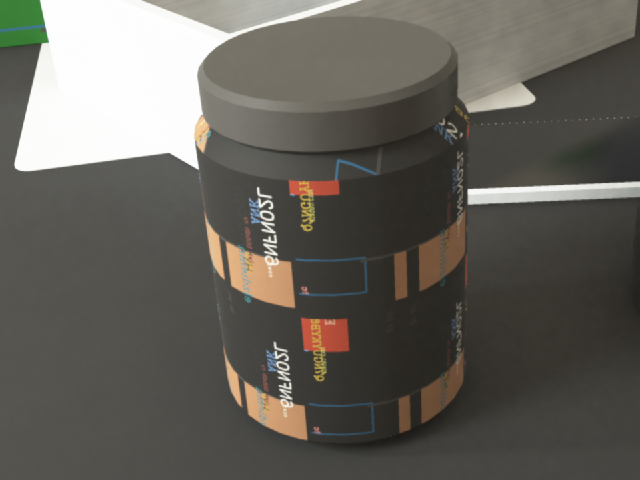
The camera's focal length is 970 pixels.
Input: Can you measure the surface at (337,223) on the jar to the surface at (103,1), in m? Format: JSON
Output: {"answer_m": 0.295}
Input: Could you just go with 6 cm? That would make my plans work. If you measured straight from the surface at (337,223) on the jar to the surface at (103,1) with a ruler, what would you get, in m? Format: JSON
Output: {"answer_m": 0.295}
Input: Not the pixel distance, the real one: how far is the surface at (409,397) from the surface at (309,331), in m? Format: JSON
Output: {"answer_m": 0.041}
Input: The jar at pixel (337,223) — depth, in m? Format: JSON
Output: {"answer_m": 0.26}
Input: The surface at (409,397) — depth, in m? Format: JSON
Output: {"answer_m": 0.296}
